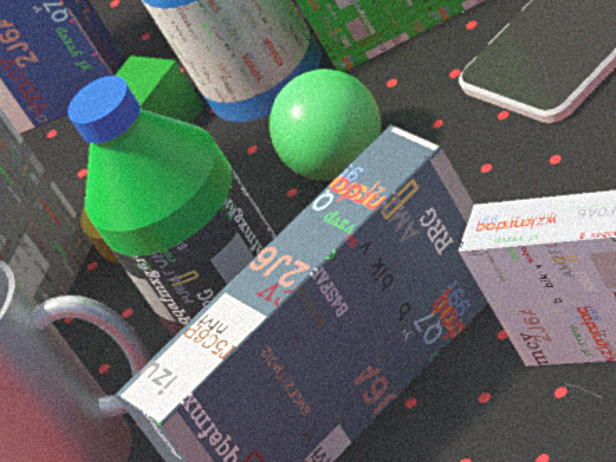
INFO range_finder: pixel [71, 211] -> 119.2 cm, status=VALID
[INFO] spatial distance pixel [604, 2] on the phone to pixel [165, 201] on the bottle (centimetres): 25.9
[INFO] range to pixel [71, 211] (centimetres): 119.2
